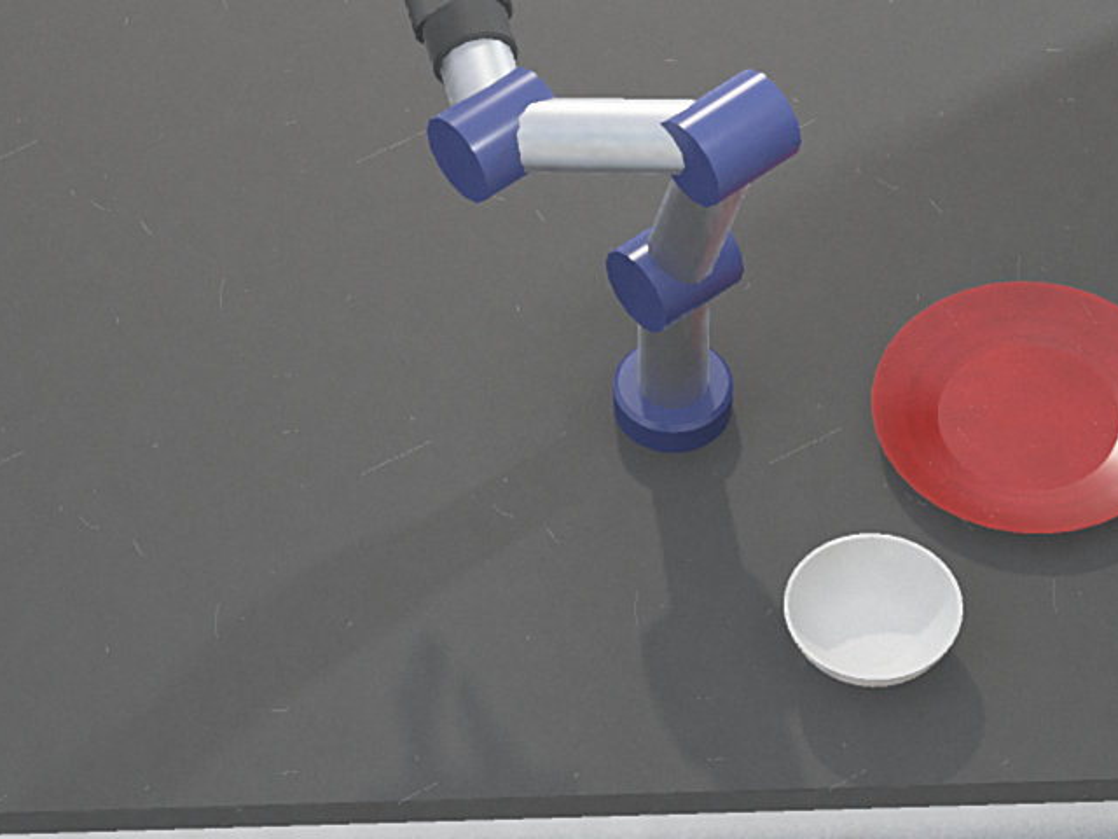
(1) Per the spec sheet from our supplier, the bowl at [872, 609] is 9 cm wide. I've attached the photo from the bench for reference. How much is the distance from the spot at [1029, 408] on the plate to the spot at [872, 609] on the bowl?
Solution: 17 cm.
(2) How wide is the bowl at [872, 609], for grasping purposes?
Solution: 9 cm.
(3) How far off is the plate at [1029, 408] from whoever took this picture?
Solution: 290 cm.
